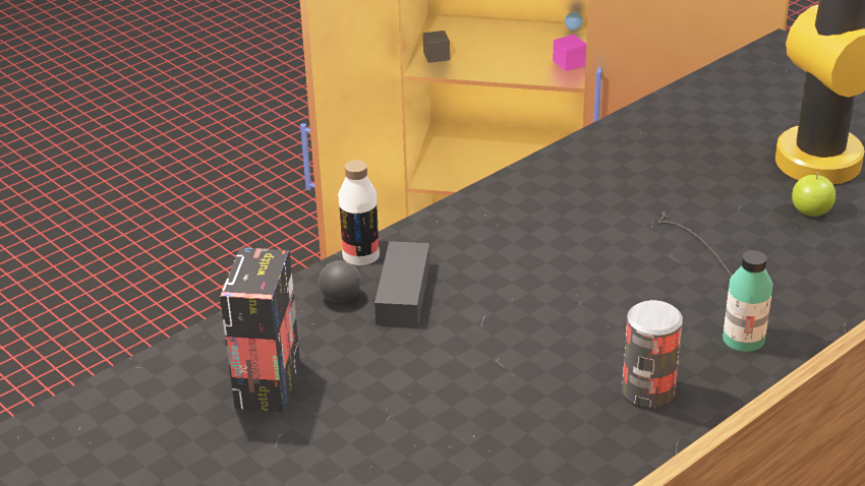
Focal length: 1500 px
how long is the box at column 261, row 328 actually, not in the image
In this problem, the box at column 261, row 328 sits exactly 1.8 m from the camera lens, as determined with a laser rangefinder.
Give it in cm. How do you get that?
Depth: about 180.0 cm (from the question)
Edges: (252, 248), (267, 410)
Span in pixels = sqrt((267 - 252)^2 + (410 - 248)^2) = 163 px
True span = depth * span in pixels / focal length = 180.0 * 163 / 1500 = 19.6 cm
